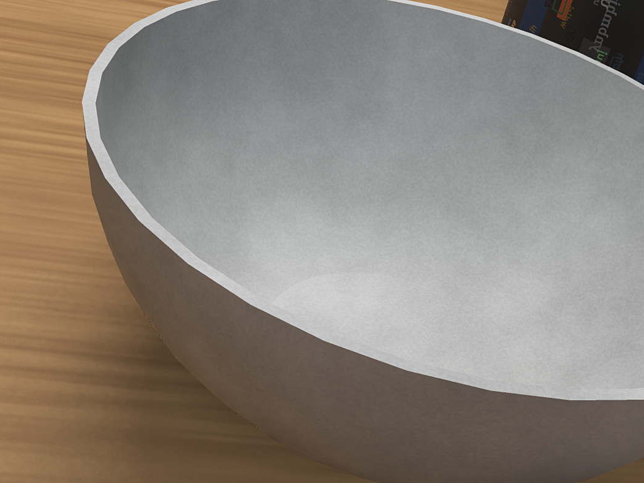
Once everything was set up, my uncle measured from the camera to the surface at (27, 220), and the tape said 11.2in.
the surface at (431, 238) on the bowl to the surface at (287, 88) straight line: 2.2in
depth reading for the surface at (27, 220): 11.2in
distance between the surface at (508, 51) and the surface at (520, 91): 0.4in
